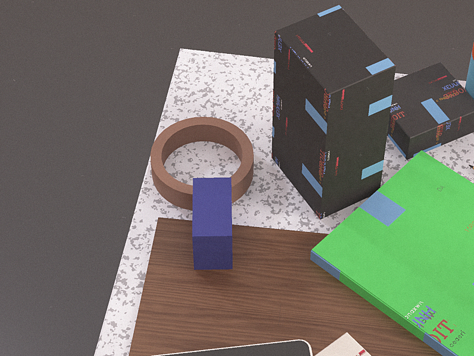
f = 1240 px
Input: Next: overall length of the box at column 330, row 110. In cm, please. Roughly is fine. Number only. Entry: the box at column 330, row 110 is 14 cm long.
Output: 14
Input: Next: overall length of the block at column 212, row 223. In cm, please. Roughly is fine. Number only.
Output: 6
